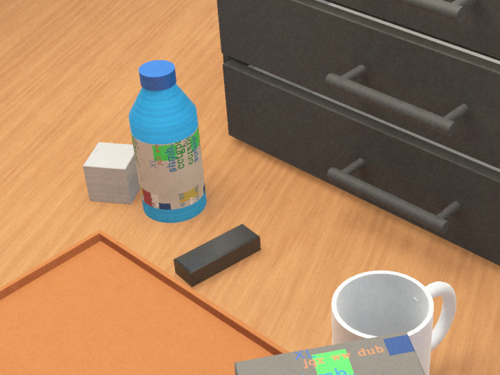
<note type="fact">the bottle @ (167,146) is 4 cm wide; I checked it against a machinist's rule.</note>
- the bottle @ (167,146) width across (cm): 4
